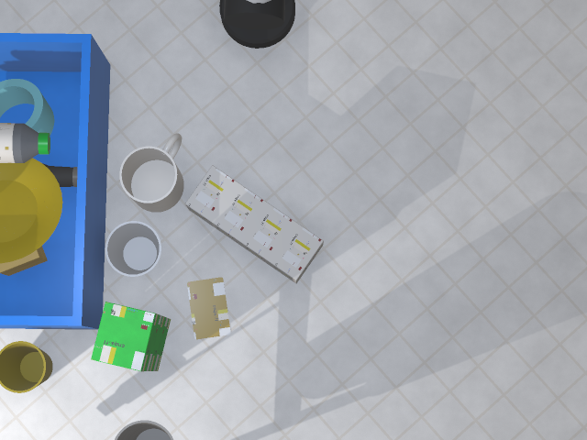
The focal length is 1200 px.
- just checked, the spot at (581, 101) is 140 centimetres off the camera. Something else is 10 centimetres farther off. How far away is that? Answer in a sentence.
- Going by the figure you gave, it's 150 centimetres.
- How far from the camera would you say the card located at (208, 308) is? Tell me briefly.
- 137 centimetres.
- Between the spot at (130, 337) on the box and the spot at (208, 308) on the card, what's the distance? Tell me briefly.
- Straight line: 17 centimetres.
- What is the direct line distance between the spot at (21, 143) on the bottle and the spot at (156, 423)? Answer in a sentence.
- I get 33 centimetres.
